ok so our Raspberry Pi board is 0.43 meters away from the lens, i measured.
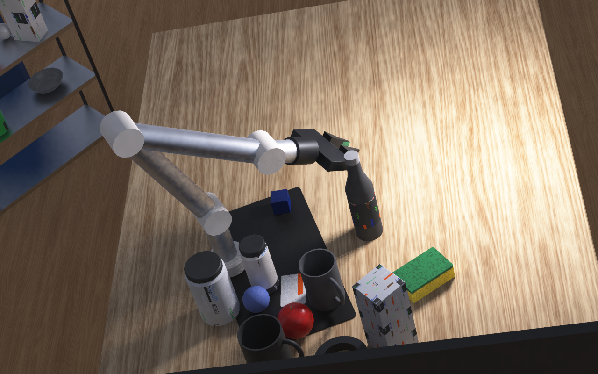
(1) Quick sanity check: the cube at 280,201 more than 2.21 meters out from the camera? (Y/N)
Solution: Y
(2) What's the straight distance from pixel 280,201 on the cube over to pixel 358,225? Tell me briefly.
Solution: 0.21 meters or so.
